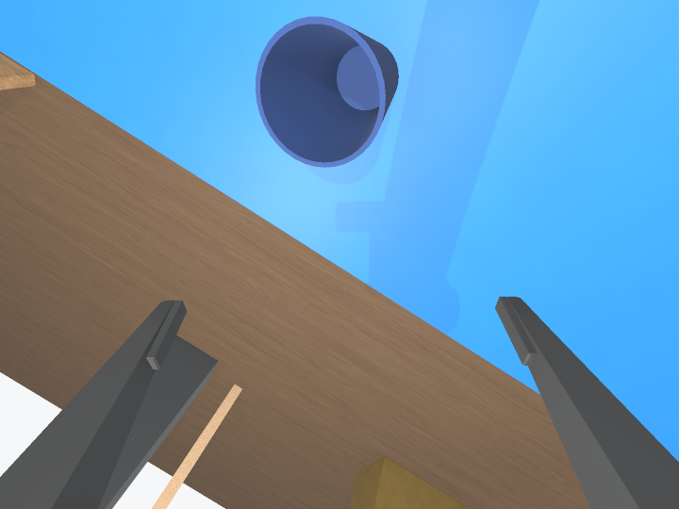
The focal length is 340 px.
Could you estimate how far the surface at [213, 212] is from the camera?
157.7 cm

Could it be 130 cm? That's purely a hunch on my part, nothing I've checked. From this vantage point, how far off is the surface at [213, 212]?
157.7 cm

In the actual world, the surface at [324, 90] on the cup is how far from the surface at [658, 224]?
27.5 cm

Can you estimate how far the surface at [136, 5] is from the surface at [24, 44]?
15.7 cm

